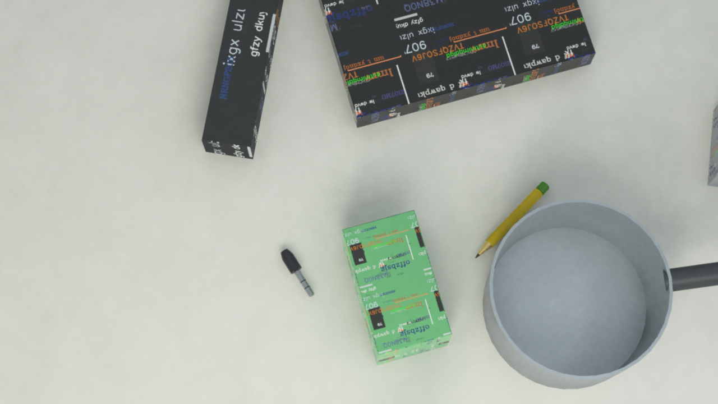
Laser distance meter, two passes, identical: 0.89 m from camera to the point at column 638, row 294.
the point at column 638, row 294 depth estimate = 0.89 m
